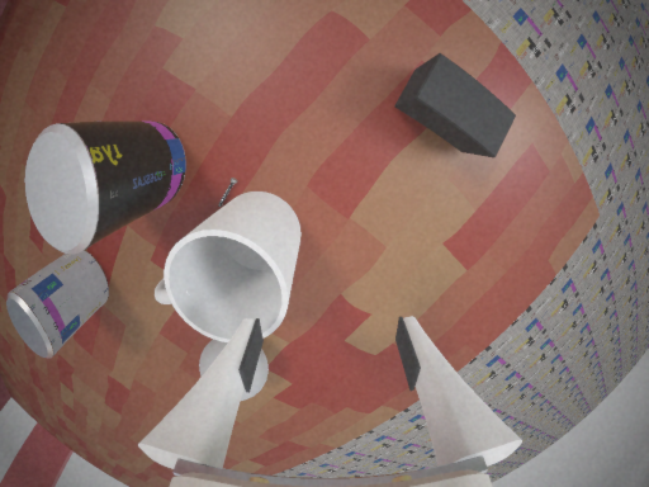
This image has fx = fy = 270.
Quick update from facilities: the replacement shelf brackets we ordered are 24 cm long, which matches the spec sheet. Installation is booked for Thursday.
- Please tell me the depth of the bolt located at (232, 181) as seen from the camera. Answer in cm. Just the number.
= 19.8
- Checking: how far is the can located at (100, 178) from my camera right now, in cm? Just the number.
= 10
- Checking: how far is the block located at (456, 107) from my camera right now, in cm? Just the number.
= 13.7
